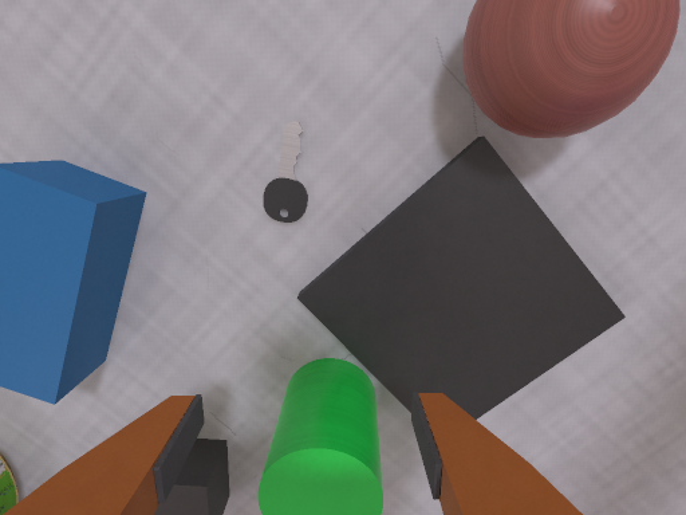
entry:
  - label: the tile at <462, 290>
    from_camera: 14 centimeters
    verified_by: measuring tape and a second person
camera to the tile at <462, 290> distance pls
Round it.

14 centimeters.

